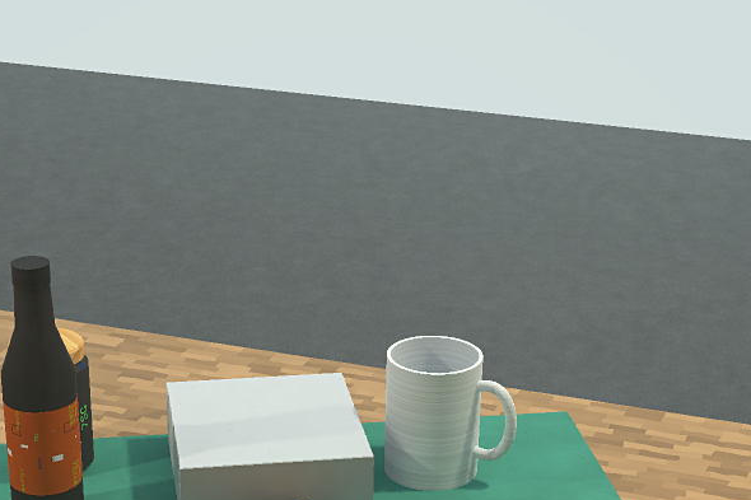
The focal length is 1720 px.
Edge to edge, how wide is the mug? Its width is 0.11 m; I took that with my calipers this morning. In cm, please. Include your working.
True size ≈ 11.0 cm, as given
There's nothing to calculate: the width is 11.0 cm.
